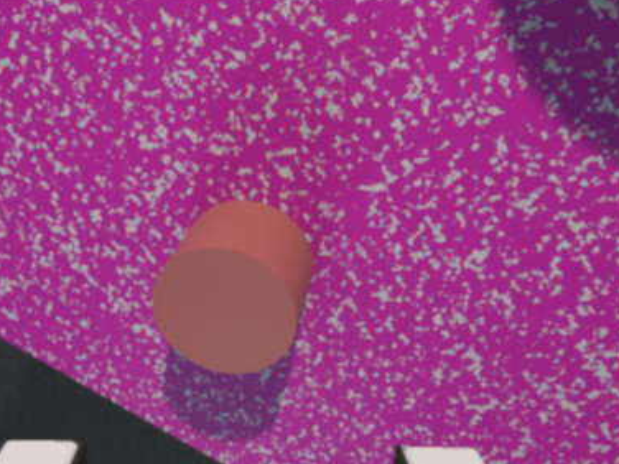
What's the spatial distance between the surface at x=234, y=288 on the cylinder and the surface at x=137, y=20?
6.2 cm.
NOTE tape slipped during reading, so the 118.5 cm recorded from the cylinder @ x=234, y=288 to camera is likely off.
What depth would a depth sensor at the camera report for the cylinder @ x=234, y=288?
14.4 cm.
